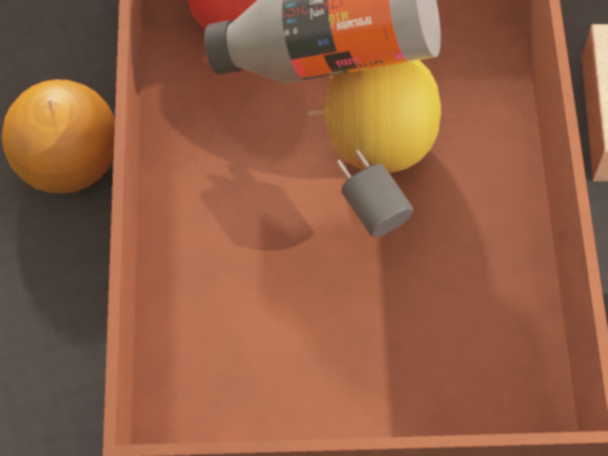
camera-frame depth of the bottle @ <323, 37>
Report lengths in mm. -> 768 mm.
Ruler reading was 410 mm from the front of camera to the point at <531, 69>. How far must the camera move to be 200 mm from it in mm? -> 210 mm.
